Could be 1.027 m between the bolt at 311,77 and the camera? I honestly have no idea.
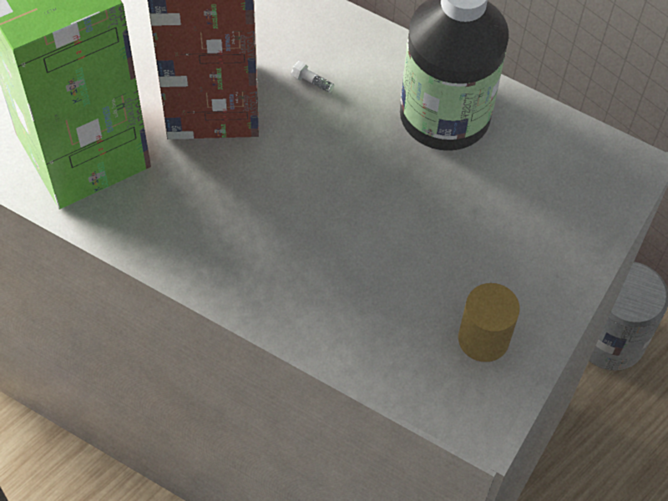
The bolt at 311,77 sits 1.015 m from the camera.
